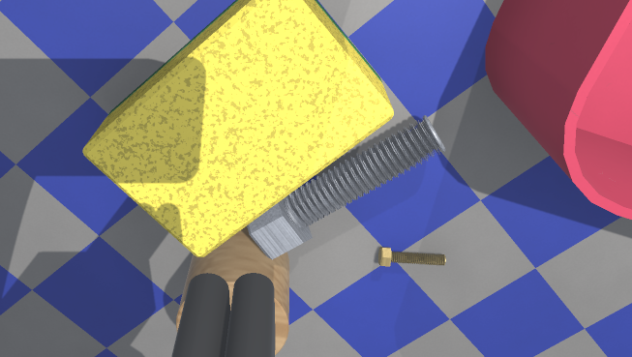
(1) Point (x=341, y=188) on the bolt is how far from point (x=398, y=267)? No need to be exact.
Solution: Approximately 2 in.
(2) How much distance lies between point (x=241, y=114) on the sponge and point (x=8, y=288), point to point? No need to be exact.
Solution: It comes to 6 in.
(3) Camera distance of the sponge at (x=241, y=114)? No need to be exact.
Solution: 8 in or so.
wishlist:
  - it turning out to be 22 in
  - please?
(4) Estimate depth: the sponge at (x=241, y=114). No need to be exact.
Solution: Around 8 in.
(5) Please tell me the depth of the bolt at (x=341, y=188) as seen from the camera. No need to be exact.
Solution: I'd estimate 9 in.
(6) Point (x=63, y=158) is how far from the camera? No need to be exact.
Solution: Depth: 9 in.
